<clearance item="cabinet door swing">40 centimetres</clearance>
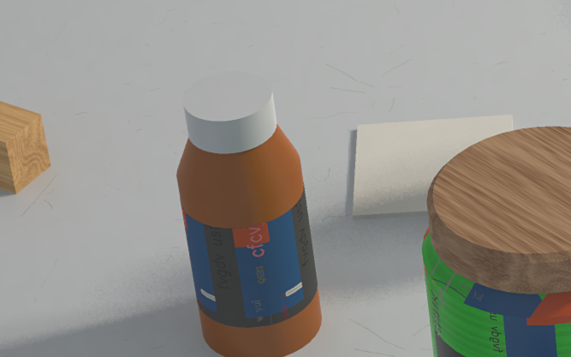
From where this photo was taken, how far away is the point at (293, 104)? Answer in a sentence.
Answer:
It's about 117 centimetres away.
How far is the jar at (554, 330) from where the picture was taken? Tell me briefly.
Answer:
89.6 centimetres from the camera.
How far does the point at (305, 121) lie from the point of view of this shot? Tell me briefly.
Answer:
115.9 centimetres.
